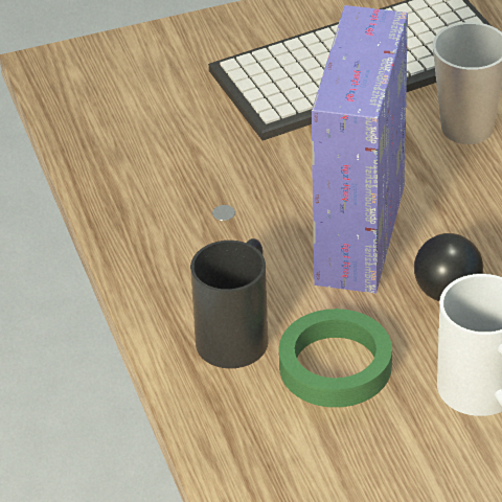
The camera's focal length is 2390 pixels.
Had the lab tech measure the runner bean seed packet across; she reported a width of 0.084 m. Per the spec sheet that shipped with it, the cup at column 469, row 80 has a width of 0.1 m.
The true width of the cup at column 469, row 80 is 0.1 m.
